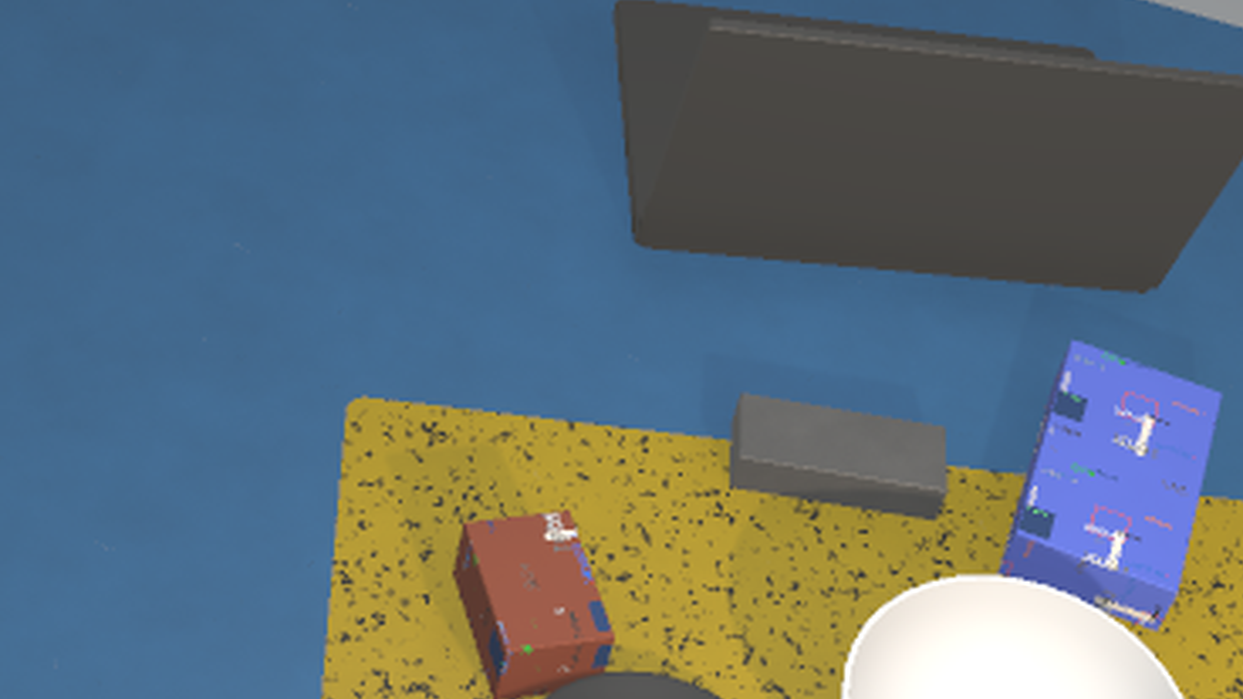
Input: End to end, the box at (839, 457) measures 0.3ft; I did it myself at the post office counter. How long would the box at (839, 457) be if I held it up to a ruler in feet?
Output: 0.3ft
